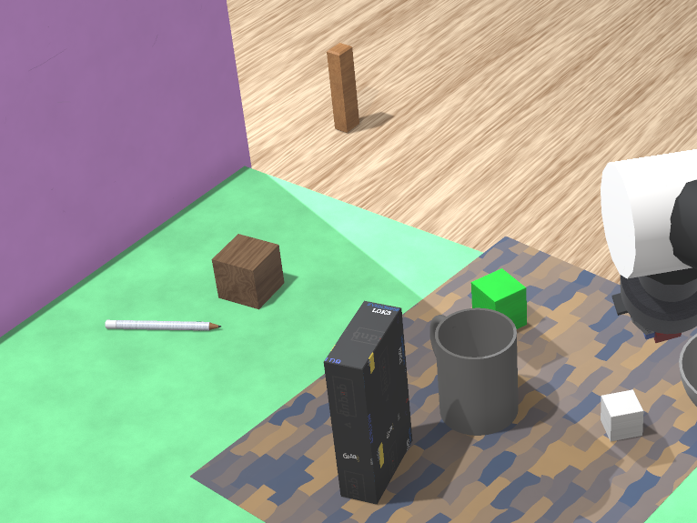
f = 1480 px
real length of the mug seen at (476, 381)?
0.13m.
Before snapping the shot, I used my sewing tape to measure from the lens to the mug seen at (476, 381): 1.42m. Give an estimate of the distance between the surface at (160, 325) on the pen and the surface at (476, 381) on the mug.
0.39m.
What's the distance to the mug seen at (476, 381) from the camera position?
1.42m.
